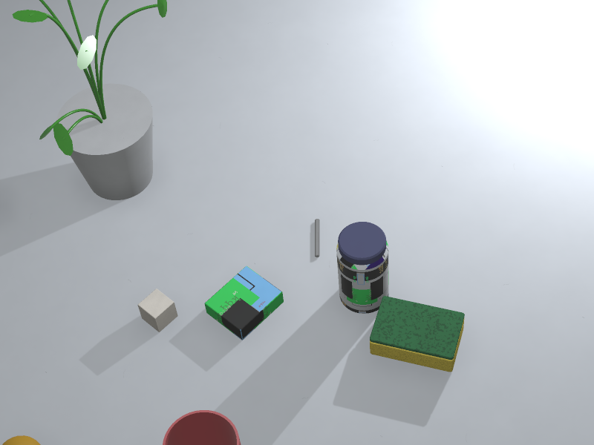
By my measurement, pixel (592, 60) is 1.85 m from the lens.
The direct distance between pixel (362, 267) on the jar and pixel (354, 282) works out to 0.03 m.
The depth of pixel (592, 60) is 1.85 m.
